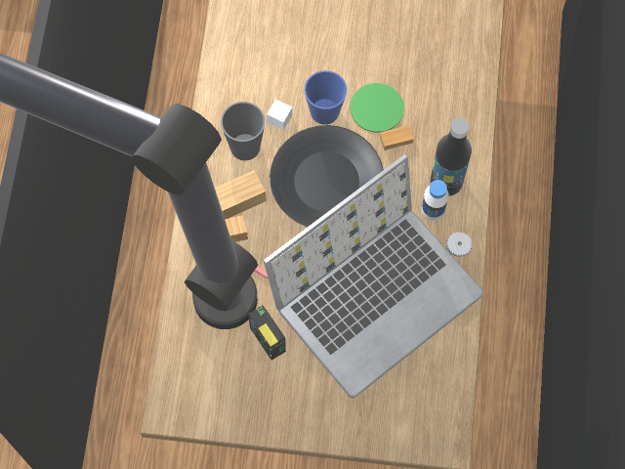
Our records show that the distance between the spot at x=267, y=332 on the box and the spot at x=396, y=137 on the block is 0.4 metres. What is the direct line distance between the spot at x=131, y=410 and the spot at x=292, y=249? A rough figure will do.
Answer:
0.9 metres
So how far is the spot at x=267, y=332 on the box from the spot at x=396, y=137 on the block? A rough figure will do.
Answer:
0.4 metres
